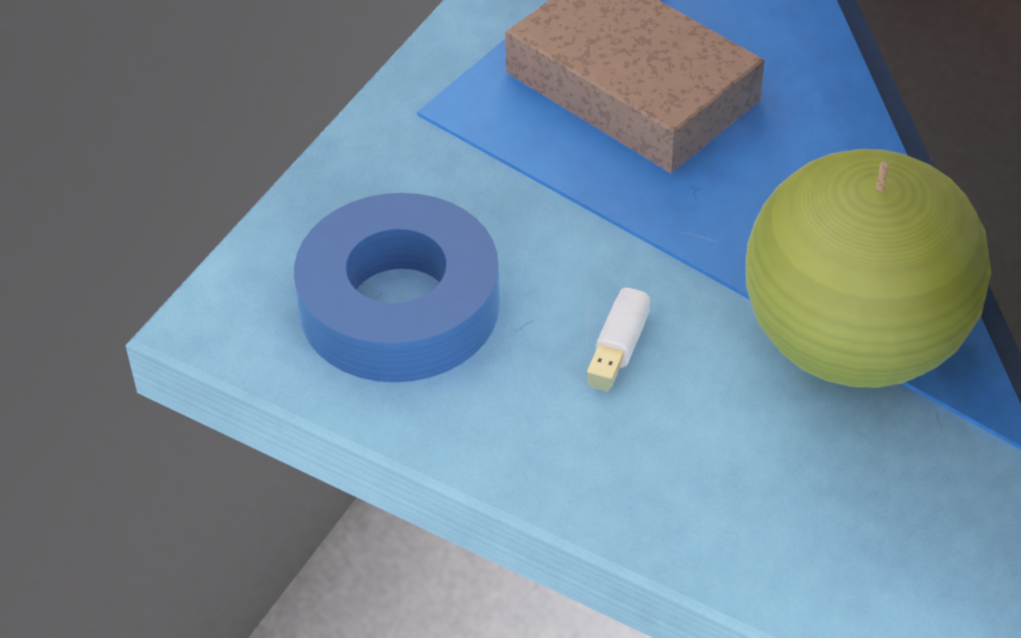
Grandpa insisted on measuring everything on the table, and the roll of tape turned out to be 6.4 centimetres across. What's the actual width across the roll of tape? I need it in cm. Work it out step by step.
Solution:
Physical span = 6.4 cm, as given
There's nothing to calculate: the width is 6.4 cm.
